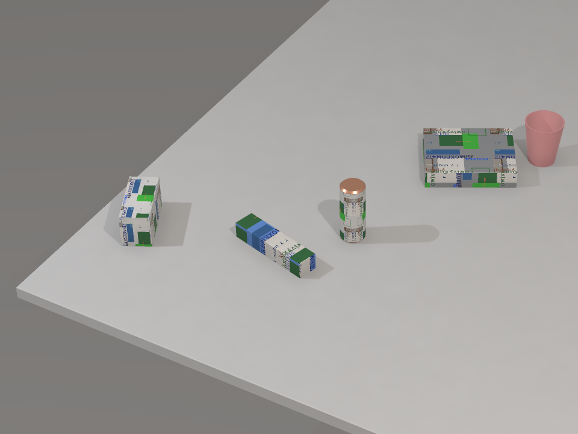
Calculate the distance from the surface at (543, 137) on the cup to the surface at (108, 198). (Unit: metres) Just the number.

1.59

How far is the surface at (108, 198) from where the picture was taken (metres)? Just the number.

4.49

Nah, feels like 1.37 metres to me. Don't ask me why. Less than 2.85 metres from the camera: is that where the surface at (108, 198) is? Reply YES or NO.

NO

